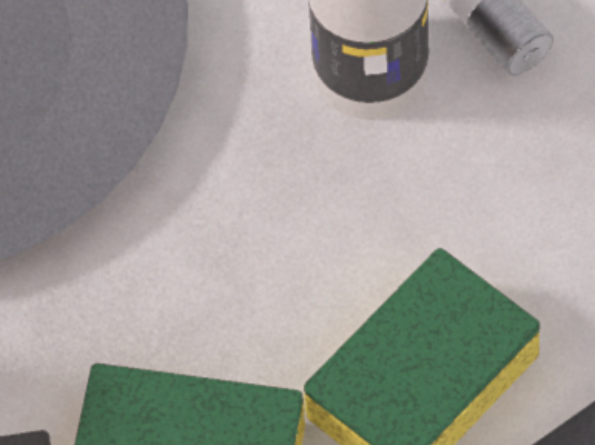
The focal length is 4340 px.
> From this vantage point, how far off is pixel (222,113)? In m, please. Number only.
1.93
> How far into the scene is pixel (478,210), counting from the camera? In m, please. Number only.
1.9
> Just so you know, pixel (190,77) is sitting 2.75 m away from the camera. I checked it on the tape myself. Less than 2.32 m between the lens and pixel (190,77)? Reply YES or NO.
NO.
